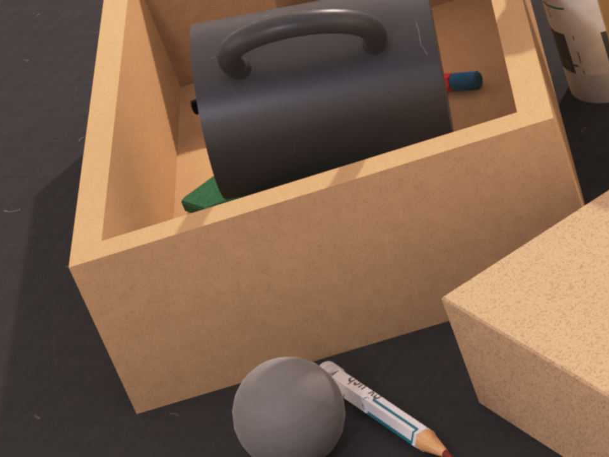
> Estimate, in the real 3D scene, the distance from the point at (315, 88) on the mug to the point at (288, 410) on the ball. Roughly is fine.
0.15 metres
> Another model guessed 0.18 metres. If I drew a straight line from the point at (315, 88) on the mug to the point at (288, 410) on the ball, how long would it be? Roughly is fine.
0.15 metres
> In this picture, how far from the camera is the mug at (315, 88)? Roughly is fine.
0.91 metres
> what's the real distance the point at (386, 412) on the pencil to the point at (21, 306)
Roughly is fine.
0.25 metres
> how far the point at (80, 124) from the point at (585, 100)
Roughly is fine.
0.29 metres
